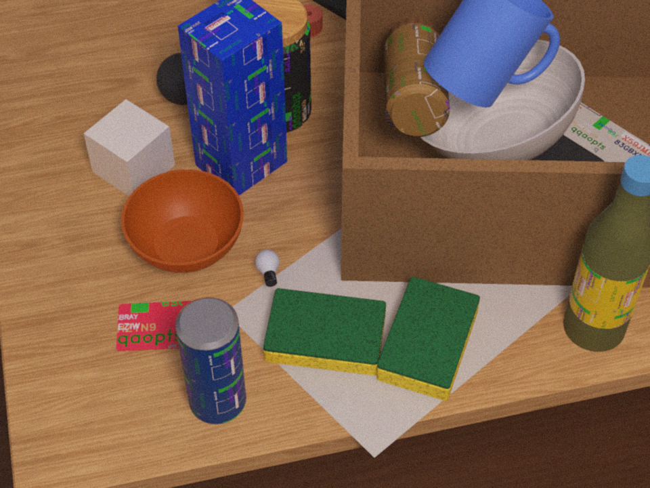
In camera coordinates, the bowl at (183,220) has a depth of 1.269 metres.
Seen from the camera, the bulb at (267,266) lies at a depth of 1.214 metres.
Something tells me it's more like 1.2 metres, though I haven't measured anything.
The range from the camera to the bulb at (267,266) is 1.214 metres.
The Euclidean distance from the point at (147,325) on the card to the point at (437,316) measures 0.278 metres.
